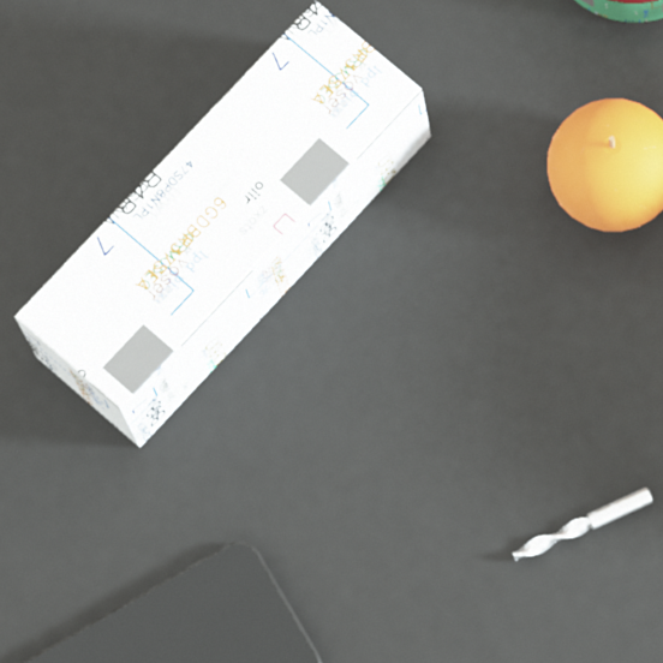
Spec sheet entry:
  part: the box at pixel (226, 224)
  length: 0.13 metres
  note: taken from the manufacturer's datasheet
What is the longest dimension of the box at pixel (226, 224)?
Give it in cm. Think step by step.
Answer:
True size = 13.0 cm (as stated)
No estimate is needed, so the answer is 13.0 cm.
